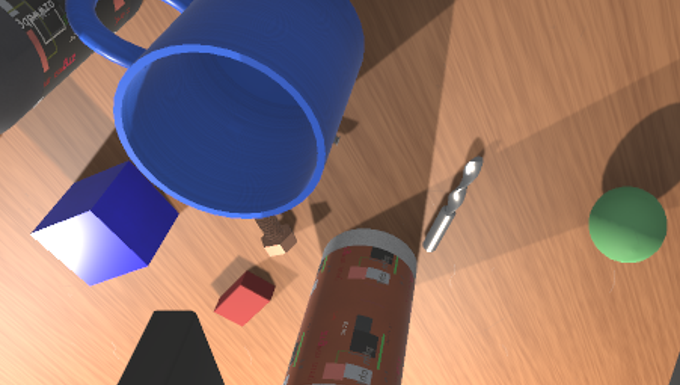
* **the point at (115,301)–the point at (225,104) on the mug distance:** 0.23 m.
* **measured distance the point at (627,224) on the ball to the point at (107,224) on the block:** 0.28 m.
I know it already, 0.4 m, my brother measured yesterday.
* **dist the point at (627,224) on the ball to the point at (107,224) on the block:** 0.4 m.
